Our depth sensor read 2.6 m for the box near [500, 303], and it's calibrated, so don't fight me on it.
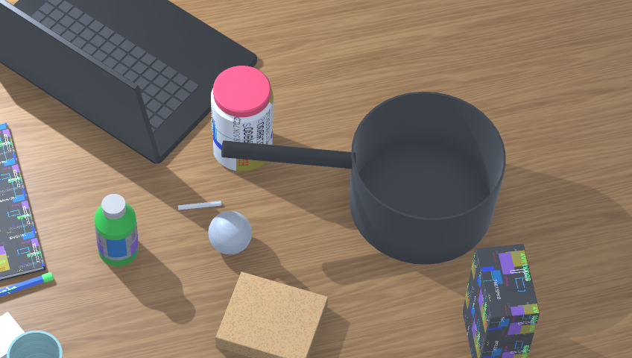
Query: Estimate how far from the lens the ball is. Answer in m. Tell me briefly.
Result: The depth is 2.8 m.
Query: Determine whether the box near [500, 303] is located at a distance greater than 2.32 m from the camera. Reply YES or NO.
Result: YES
